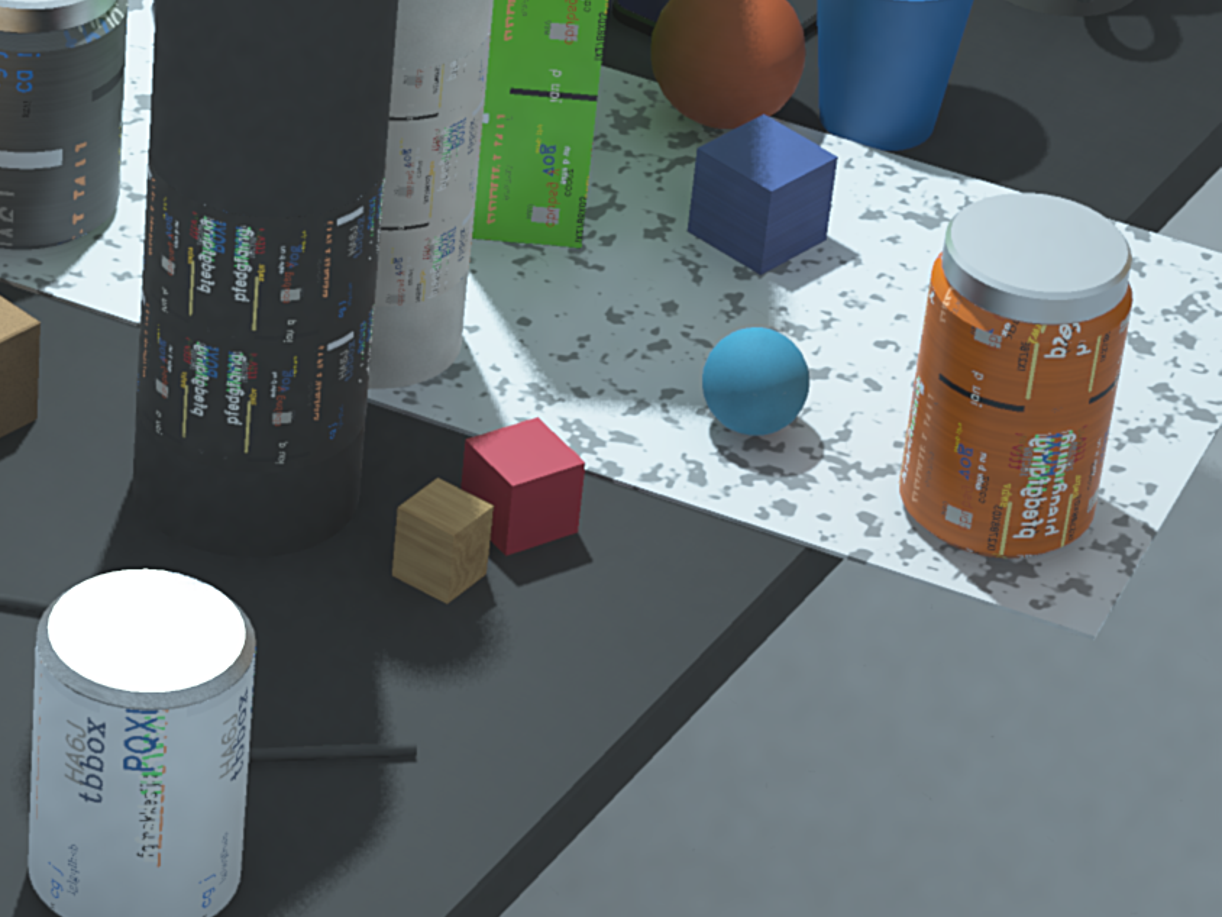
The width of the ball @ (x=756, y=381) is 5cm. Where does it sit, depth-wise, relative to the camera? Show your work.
Real size = 5.0 cm (your figure)
Edges: (718, 419), (793, 344)
Apparent size = sqrt((793 - 718)**2 + (419 - 344)**2) = 106 px
Focal length ~ 5170 px
Distance from the camera = focal length * real size / apparent size = 5170 * 5.0 / 106 = 243.9 cm
